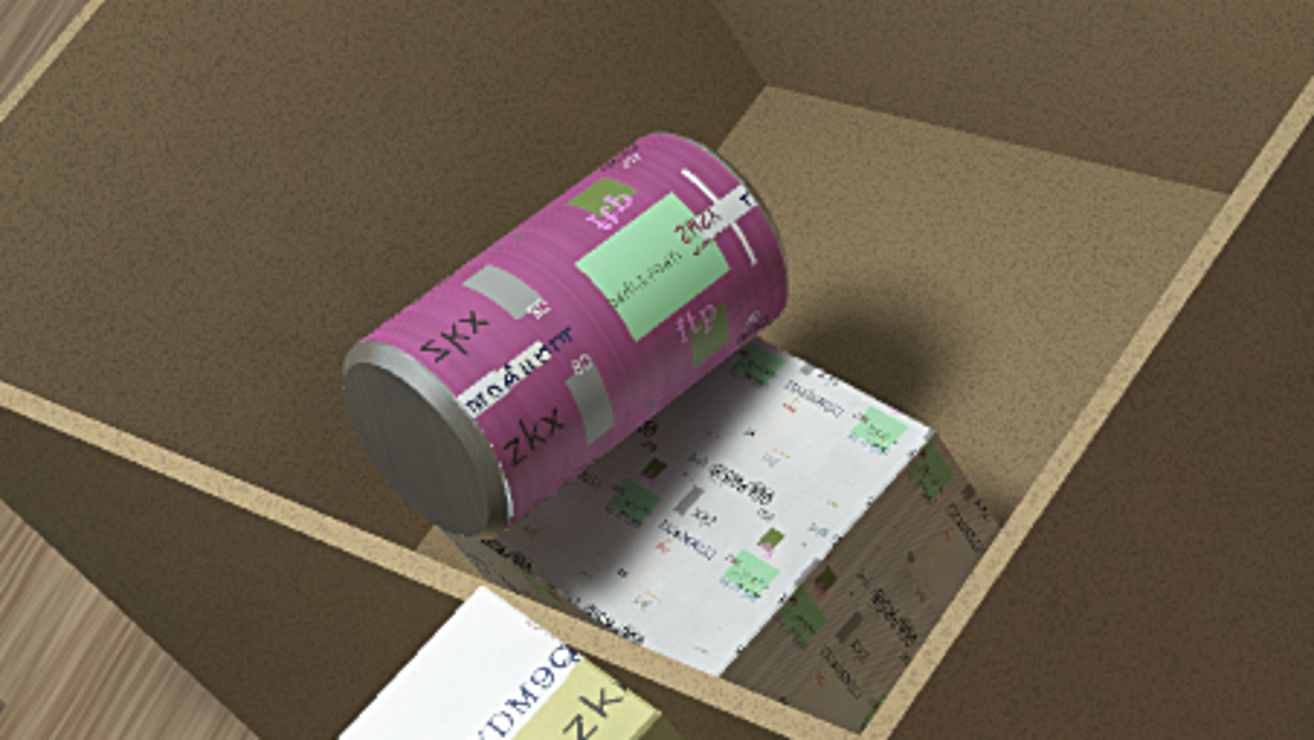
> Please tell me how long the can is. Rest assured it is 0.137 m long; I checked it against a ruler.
0.137 m
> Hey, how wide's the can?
0.067 m
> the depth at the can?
0.849 m
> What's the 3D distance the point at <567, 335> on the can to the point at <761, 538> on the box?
0.083 m
